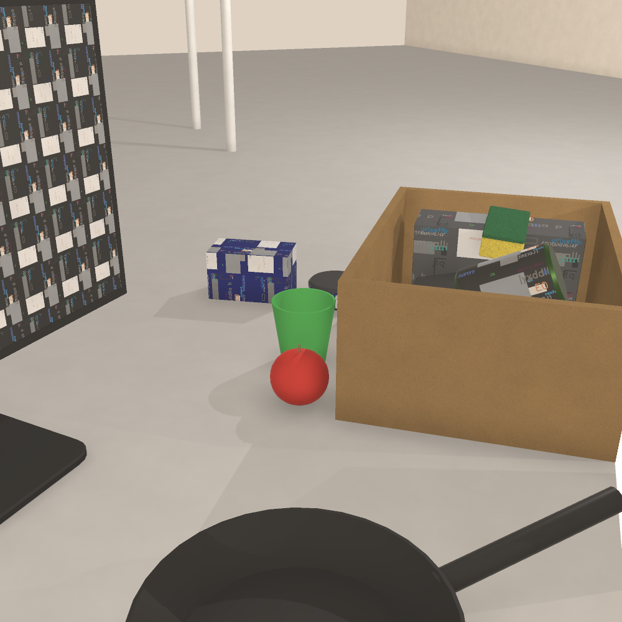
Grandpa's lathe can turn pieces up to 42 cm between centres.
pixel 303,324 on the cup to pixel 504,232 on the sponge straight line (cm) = 29.7
